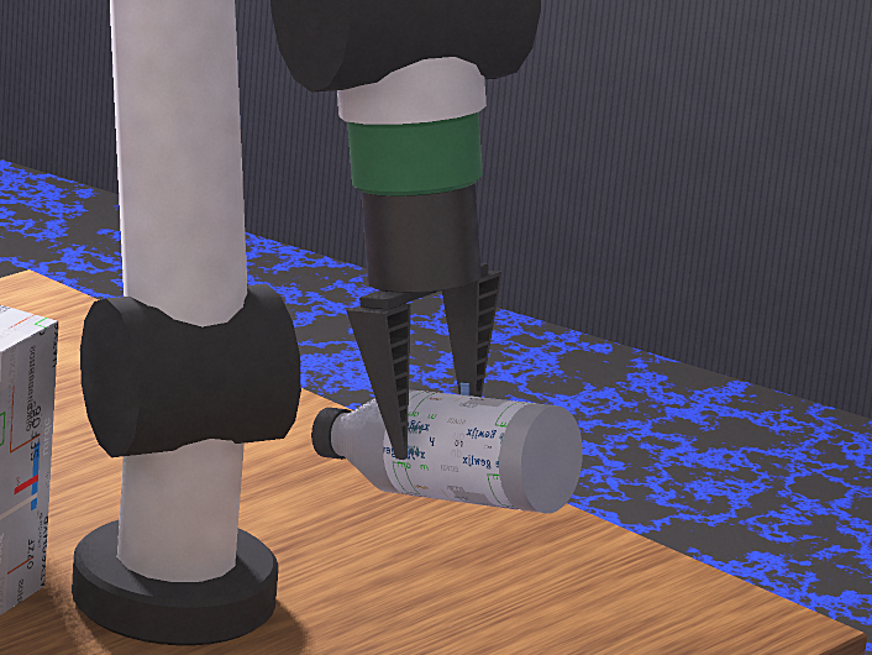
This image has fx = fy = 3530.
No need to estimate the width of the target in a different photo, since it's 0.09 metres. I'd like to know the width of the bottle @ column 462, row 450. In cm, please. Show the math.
Depth ≈ 202.0 cm
Endpoints: (440, 498), (452, 395)
Size in pixels = √((452 - 440)² + (498 - 395)²) = 104 px
Real size = depth × size in pixels / focal length = 202.0 × 104 / 3530 = 6.0 cm
